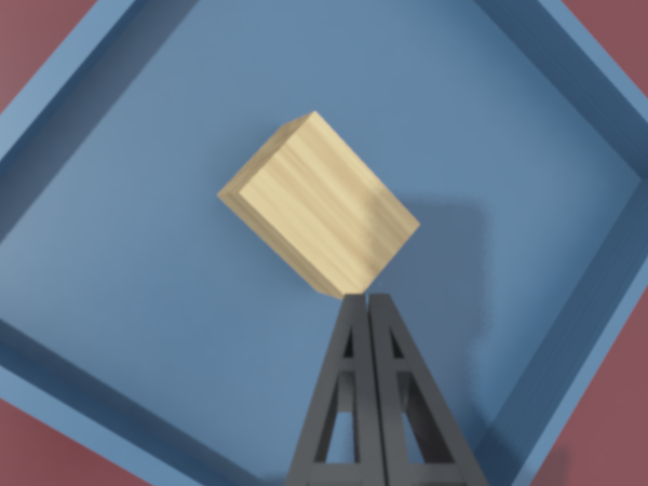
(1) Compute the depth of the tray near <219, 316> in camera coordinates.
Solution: 0.19 metres.
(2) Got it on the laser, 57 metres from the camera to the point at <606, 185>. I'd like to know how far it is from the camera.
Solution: About 0.24 metres, going by the photo. Is 57 metres a typo?
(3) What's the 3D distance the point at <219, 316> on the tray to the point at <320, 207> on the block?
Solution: 0.05 metres.
